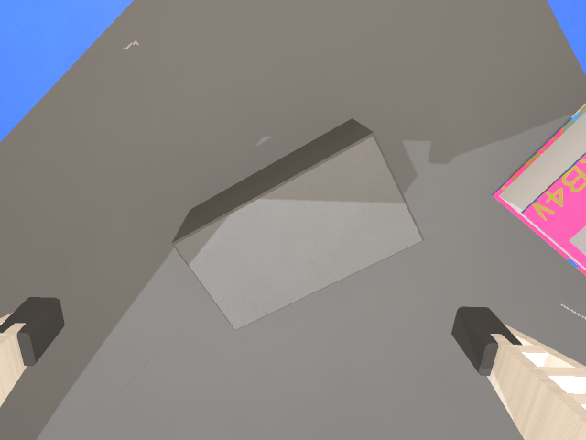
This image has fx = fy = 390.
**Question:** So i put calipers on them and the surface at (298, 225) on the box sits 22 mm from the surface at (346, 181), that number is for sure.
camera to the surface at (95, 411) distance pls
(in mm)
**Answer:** 209 mm

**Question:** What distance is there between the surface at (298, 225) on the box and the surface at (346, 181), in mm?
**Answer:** 22 mm

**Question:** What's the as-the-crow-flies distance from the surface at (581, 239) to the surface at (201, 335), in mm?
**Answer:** 167 mm

